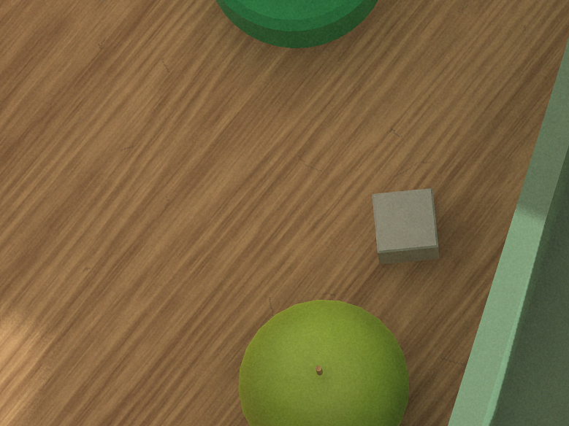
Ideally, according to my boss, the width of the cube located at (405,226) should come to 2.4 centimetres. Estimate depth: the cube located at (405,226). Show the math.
Physical size ≈ 2.6 cm
Endpoints: (376, 229), (435, 223)
Apparent size = √((435 - 376)² + (229 - 223)²) = 59 px
Focal length ≈ 2680 px
Distance from the camera = focal length × physical size / apparent size = 2680 × 2.6 / 59 = 118.1 cm
